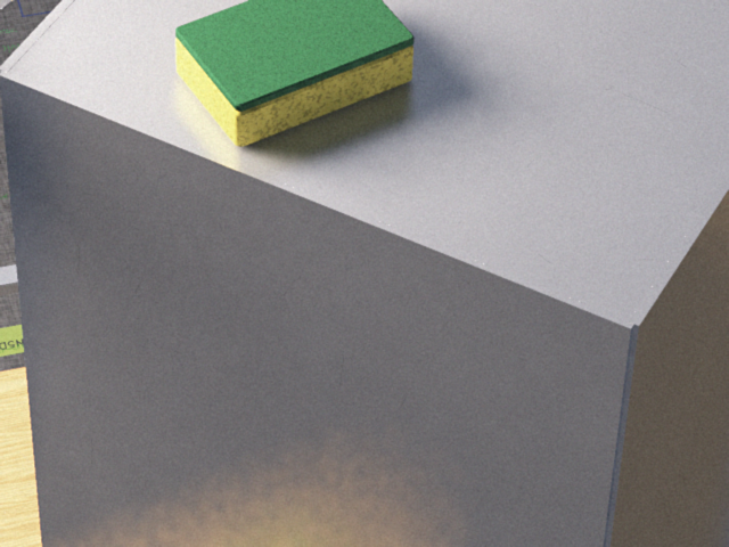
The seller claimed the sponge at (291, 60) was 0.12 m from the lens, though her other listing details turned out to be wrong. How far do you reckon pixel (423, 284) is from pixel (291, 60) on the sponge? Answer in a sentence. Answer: The 3D distance between pixel (291, 60) on the sponge and pixel (423, 284) comes to 0.14 m.
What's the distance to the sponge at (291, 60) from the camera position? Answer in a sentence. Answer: The sponge at (291, 60) has a depth from the camera of 1.63 m.
